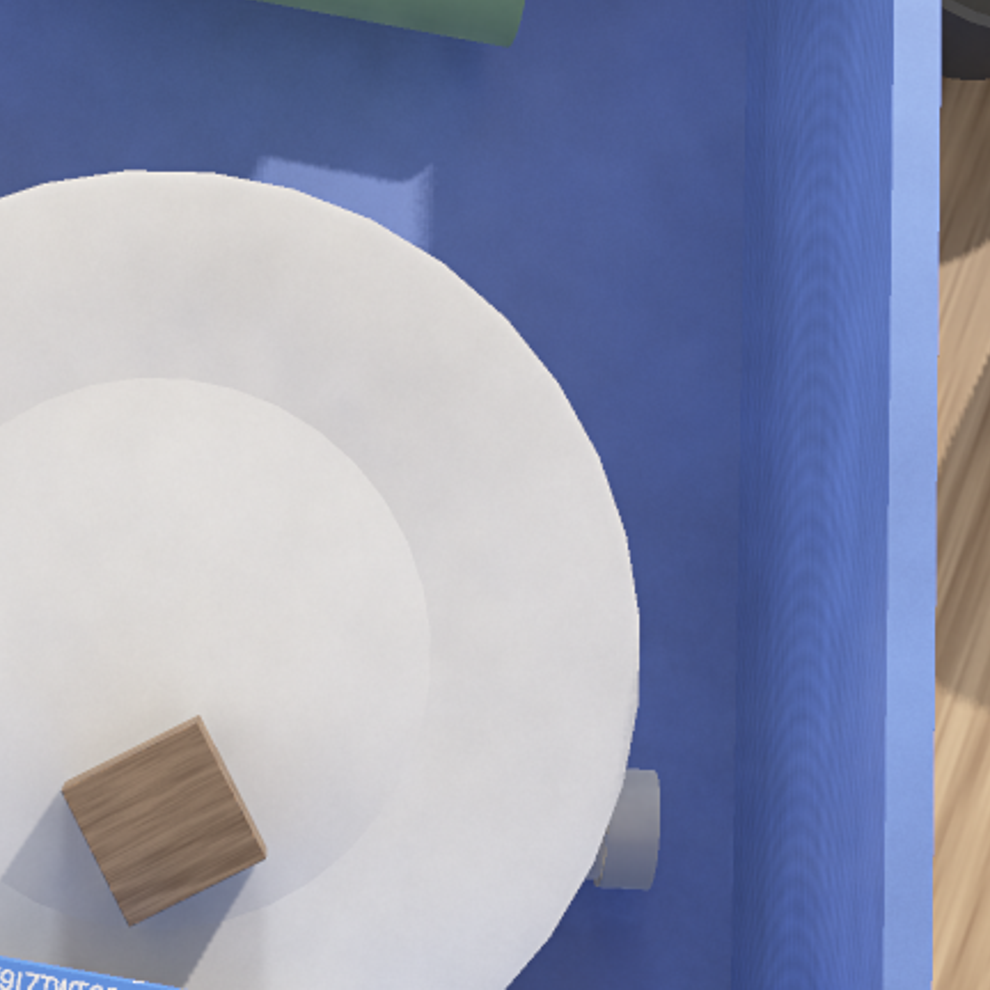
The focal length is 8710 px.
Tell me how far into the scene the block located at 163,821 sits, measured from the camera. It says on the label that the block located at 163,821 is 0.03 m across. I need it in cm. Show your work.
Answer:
True size = 3.0 cm (as stated)
Endpoints: (93, 855), (235, 785)
Size in pixels = √((235 − 93)² + (855 − 785)²) = 158 px
Depth = focal length × true size / size in pixels = 8710 × 3.0 / 158 = 165.4 cm
